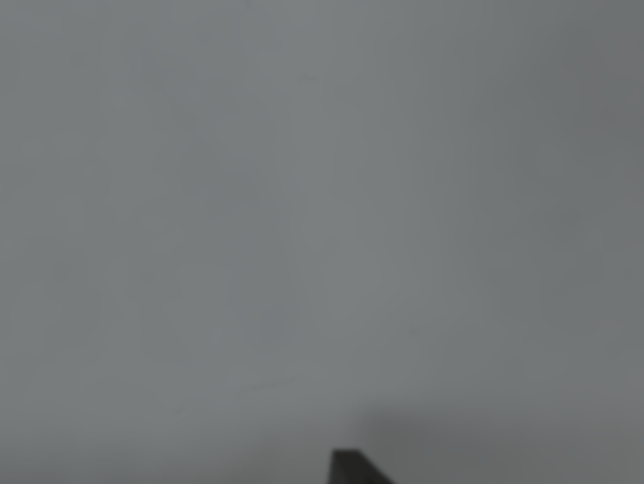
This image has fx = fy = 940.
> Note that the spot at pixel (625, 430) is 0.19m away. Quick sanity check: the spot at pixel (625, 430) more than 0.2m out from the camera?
No.
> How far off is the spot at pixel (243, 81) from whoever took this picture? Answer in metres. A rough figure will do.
0.12m.
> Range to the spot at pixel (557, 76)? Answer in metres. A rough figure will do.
0.14m.
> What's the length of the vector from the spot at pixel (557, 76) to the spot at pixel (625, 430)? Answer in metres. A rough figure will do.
0.08m.
